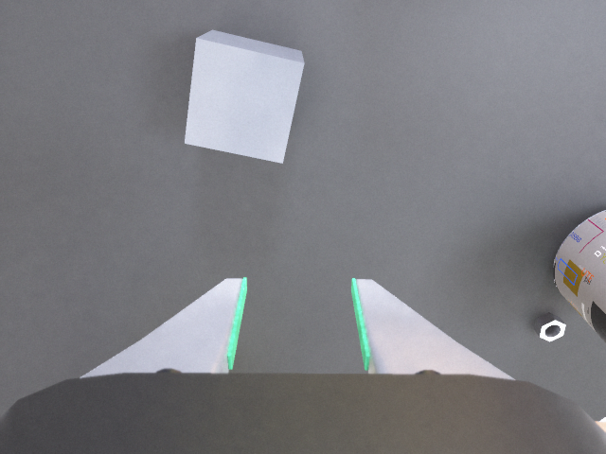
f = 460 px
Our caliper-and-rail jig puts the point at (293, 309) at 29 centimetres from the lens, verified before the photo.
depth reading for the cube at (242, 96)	19 centimetres
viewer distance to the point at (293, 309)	29 centimetres
